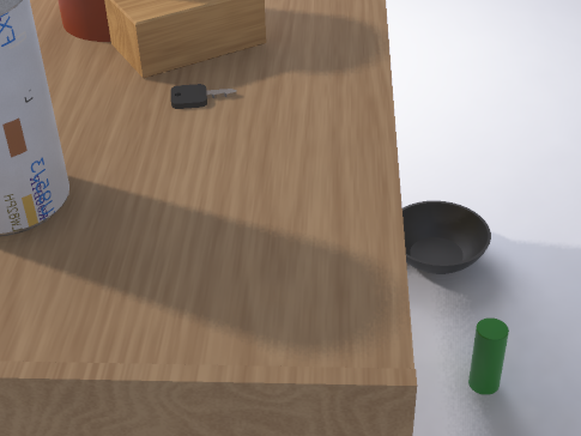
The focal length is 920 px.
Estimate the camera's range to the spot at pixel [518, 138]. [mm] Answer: 1084 millimetres
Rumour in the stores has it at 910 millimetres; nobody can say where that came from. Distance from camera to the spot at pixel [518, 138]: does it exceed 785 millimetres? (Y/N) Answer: Y
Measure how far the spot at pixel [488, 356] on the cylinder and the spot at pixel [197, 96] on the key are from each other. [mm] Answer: 341 millimetres
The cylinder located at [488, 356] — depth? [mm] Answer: 747 millimetres
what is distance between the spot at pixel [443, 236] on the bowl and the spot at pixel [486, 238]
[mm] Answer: 56 millimetres
